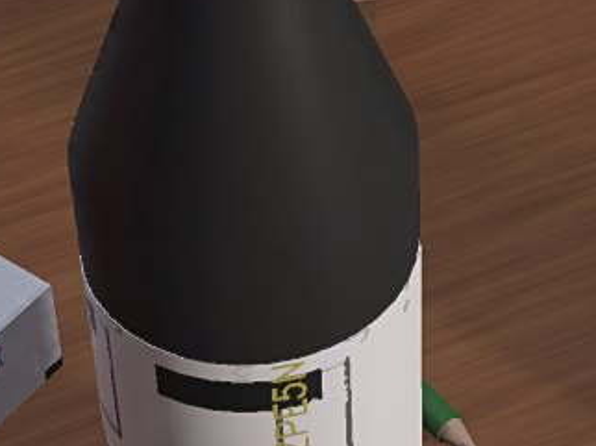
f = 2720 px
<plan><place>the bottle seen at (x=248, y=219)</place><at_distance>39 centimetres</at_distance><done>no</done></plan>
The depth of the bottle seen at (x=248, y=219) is 43.8 centimetres.
